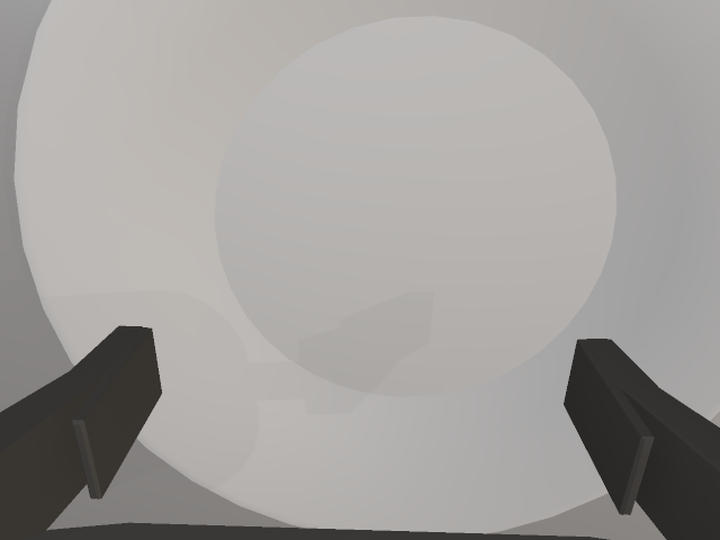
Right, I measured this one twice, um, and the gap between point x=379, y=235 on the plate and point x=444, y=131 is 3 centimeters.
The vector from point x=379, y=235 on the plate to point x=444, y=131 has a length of 3 centimeters.
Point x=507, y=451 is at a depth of 16 centimeters.
